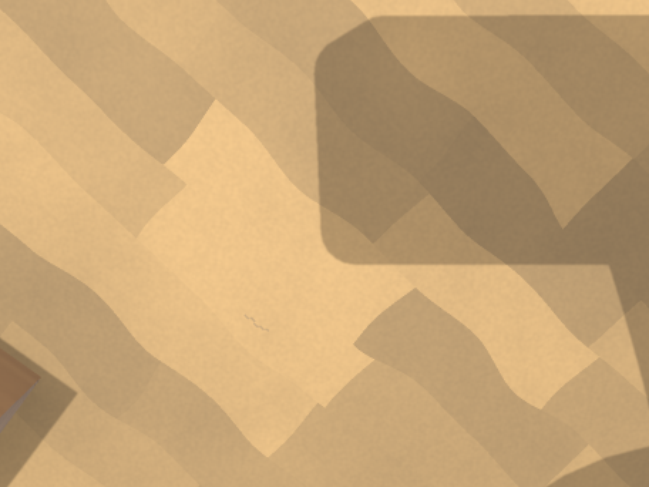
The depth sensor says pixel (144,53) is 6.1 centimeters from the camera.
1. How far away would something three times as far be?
18.3 centimeters.
